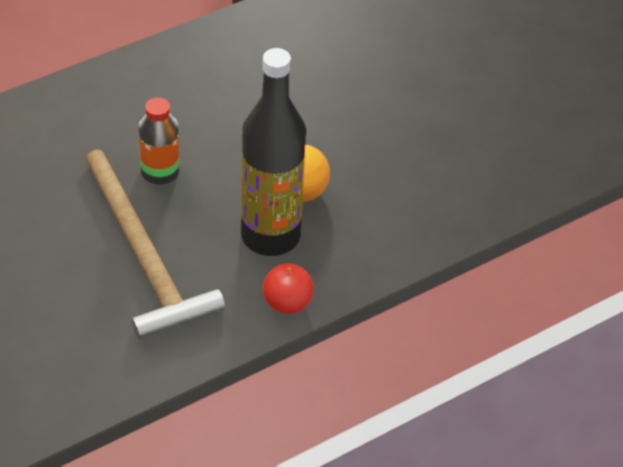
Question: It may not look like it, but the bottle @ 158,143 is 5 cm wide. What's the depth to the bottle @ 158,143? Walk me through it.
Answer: True size = 5.0 cm, as given
Opposite edges: (139, 141), (177, 140)
Apparent size = √((177 - 139)² + (141 - 140)²) = 38 px
Focal length ≈ 1610 px
Depth = focal length · true size / apparent size = 1610 · 5.0 / 38 = 211.8 cm
